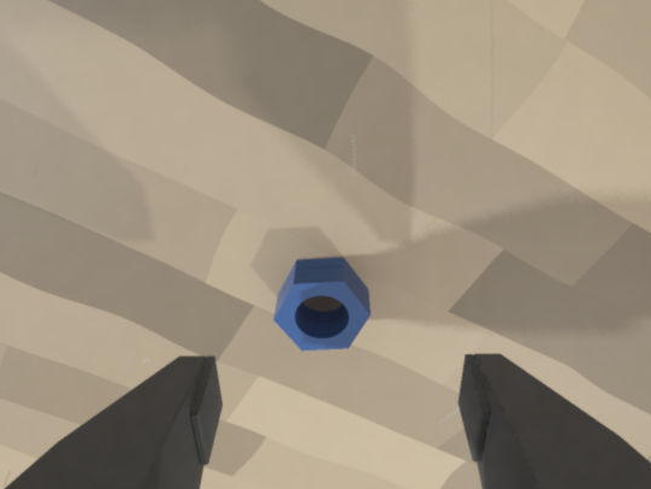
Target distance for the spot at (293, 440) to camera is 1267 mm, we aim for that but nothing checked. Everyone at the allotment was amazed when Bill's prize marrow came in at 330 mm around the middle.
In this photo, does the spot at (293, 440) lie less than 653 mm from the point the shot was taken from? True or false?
True
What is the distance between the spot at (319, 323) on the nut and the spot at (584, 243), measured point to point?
87 mm
